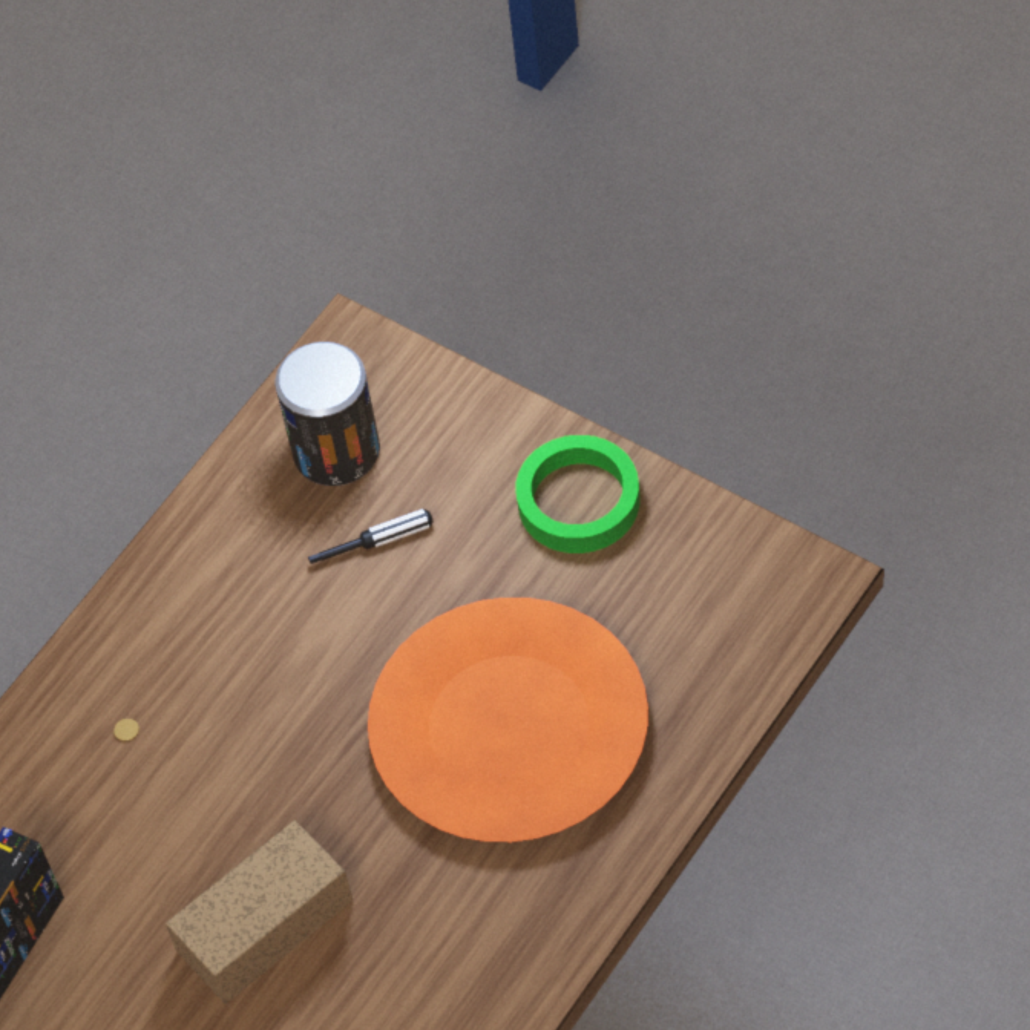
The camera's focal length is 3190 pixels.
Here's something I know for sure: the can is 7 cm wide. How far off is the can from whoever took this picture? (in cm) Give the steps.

Real size = 7.0 cm (as stated)
Endpoints: (286, 424), (371, 403)
Size in the image = √((371 − 286)² + (424 − 403)²) = 88 px
Distance from the camera = focal length × real size ÷ size in the image = 3190 × 7.0 ÷ 88 = 253.8 cm
